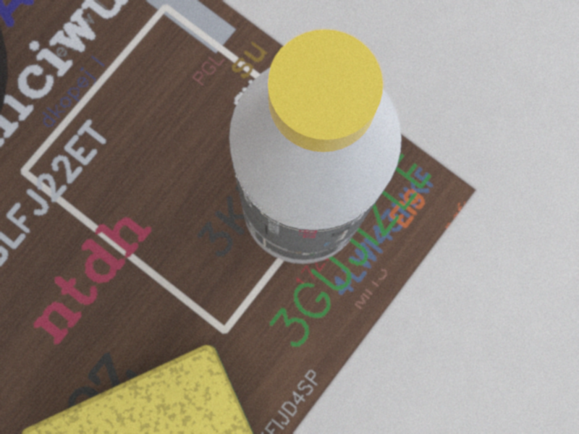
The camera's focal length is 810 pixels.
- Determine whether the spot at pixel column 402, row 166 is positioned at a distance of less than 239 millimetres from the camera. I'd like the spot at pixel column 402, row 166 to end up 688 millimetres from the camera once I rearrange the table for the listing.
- no
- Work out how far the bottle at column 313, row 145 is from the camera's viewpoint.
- roughly 214 millimetres
